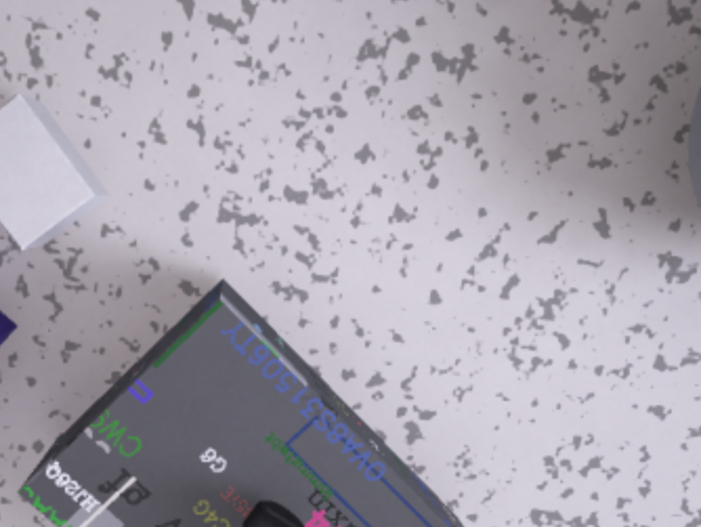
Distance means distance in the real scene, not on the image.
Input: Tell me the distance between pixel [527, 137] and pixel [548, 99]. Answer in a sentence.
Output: A straight line from pixel [527, 137] to pixel [548, 99] would be 1.6 cm long.
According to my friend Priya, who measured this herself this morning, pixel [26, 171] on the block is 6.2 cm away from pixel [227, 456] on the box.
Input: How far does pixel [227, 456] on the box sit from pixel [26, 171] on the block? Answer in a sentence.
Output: In the real scene, pixel [26, 171] on the block and pixel [227, 456] on the box are separated by 6.2 cm, point to point.
